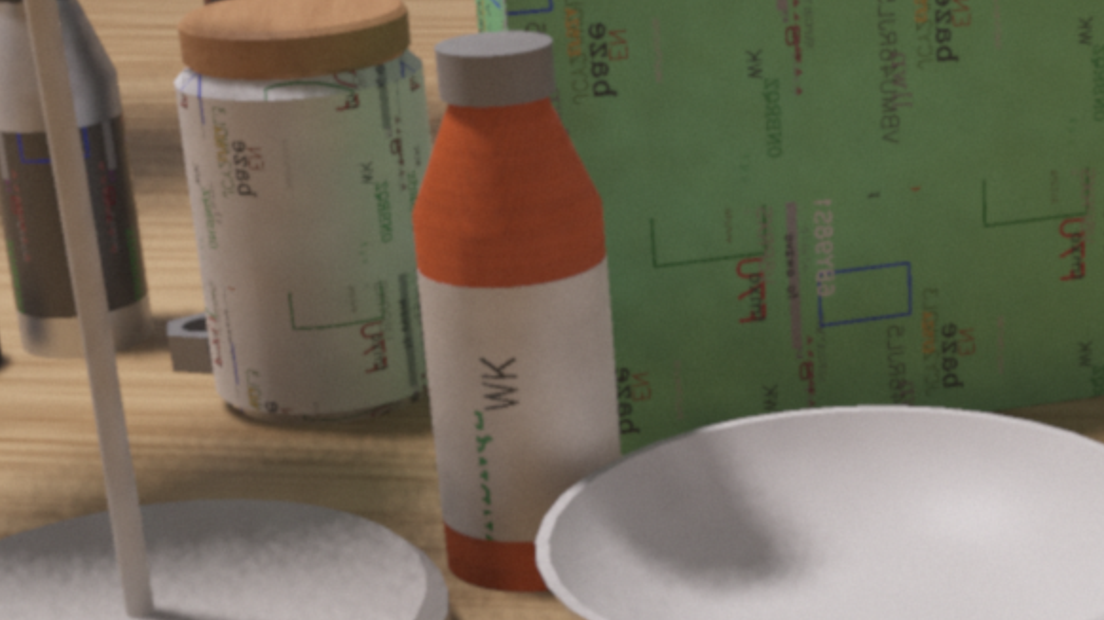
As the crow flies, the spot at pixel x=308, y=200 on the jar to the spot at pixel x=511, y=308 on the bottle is 15 centimetres.
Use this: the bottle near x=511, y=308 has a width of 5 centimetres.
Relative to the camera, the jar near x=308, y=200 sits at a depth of 73 centimetres.
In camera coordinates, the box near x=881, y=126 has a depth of 71 centimetres.
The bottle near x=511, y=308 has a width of 5 centimetres.
